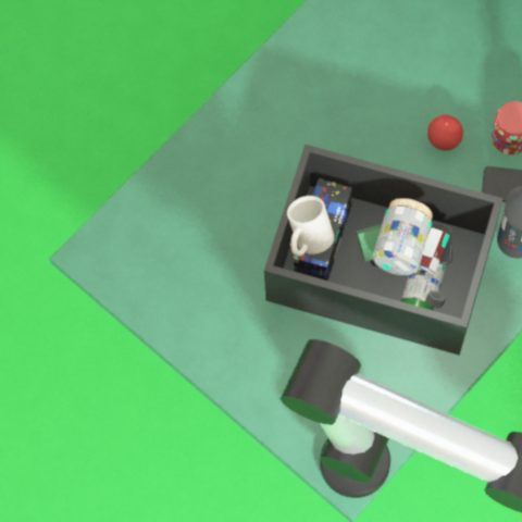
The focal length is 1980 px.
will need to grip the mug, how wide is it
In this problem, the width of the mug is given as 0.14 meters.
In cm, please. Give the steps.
Real span = 14.0 cm (from the question)
So the width is 14.0 cm.
